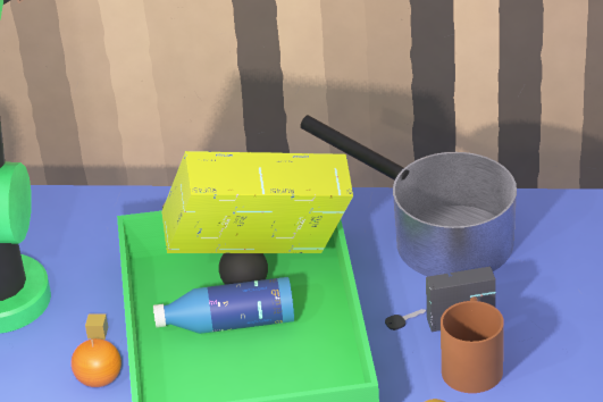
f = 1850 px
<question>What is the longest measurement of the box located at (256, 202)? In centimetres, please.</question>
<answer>24 cm.</answer>
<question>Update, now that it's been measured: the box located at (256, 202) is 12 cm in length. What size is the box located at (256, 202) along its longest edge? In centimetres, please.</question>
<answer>12 cm.</answer>
